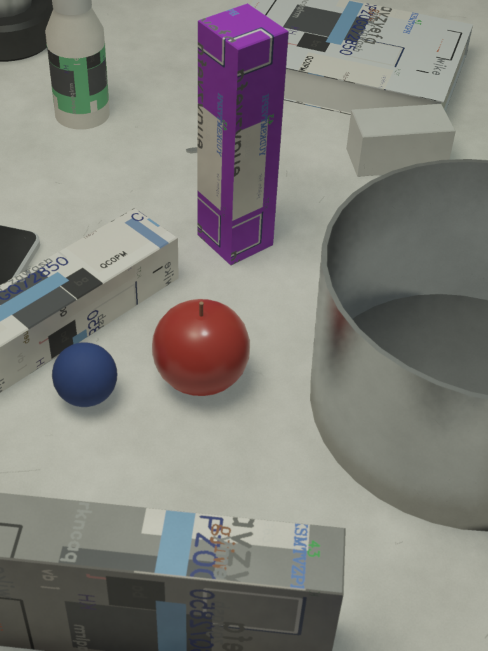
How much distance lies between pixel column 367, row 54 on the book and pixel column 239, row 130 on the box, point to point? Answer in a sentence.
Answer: The vector from pixel column 367, row 54 on the book to pixel column 239, row 130 on the box has a length of 27.7 cm.
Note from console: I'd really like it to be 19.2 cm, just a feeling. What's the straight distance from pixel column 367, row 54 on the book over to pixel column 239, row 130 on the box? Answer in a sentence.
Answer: From pixel column 367, row 54 on the book to pixel column 239, row 130 on the box it is 27.7 cm.
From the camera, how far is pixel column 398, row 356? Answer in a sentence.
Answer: The distance between the lens and pixel column 398, row 356 is 66.5 cm.
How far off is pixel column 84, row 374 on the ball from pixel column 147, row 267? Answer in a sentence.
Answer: The straight-line distance between pixel column 84, row 374 on the ball and pixel column 147, row 267 is 10.7 cm.
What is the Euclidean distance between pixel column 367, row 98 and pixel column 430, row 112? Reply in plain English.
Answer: Straight-line distance, pixel column 367, row 98 to pixel column 430, row 112: 6.8 cm.
